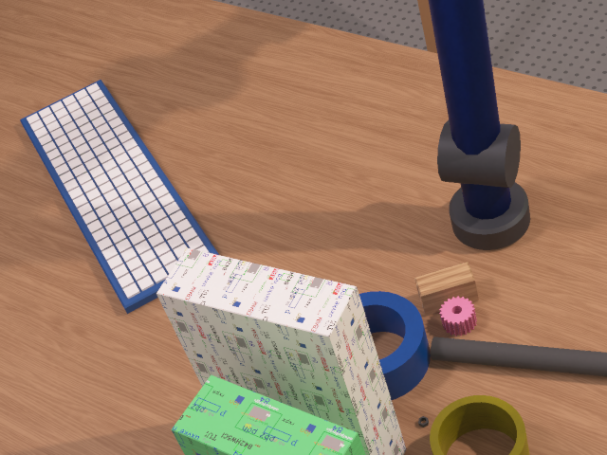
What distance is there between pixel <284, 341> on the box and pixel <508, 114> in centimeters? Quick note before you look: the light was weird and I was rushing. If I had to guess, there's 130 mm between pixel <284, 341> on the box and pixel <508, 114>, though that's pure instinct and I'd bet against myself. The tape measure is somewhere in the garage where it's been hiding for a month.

60.2 centimetres

